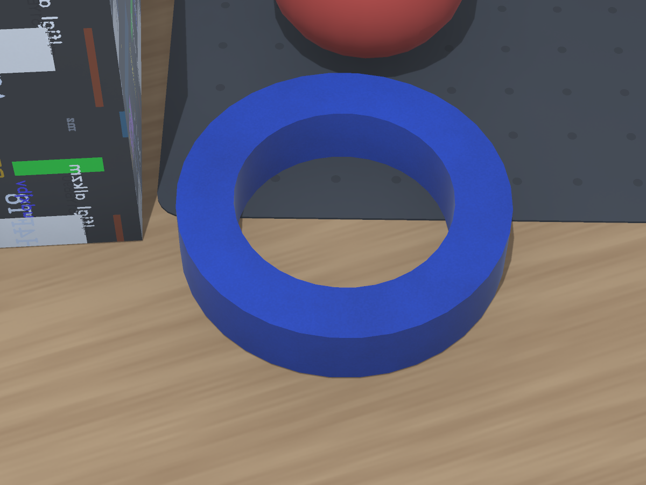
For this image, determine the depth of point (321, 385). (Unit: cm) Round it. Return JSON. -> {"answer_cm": 51}
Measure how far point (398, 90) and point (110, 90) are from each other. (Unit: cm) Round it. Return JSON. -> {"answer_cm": 12}
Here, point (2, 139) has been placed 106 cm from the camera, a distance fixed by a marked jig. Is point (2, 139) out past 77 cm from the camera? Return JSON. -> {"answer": true}
